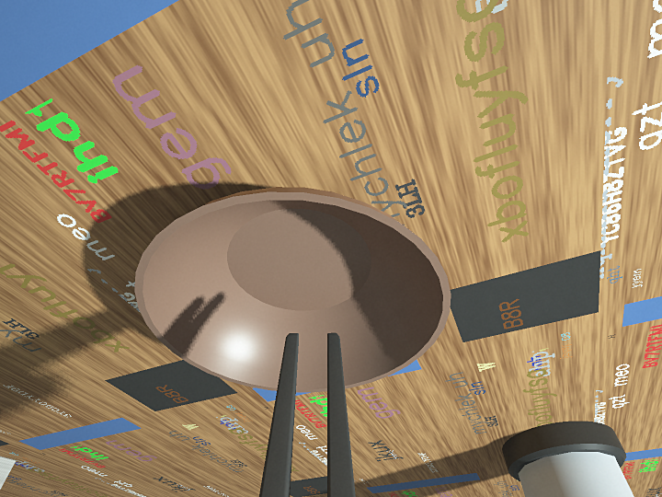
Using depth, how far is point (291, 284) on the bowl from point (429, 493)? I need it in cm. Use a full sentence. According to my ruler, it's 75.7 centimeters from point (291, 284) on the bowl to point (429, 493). From point (291, 284) on the bowl to point (429, 493) it is 75.7 centimeters.
